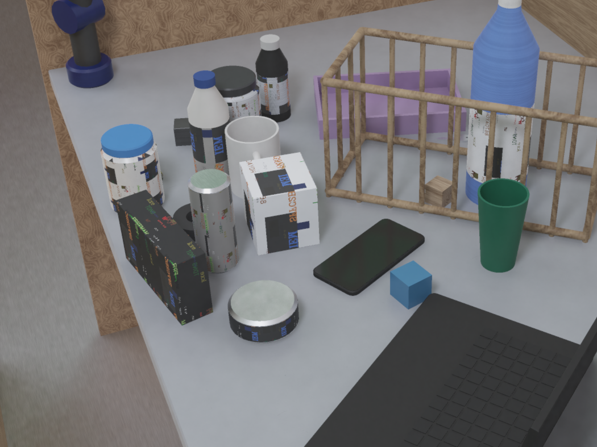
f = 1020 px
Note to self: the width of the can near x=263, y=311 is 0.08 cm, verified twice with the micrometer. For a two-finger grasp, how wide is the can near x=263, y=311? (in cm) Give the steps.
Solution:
0.08 cm can't be right, so I'll go by the picture.
Distance ≈ 123.0 cm
Edge pixels: (229, 315), (298, 308)
Apparent span = sqrt((298 - 229)^2 + (315 - 308)^2) = 69 px
True span = distance * apparent span / focal length = 123.0 * 69 / 1020 = 8.3 cm
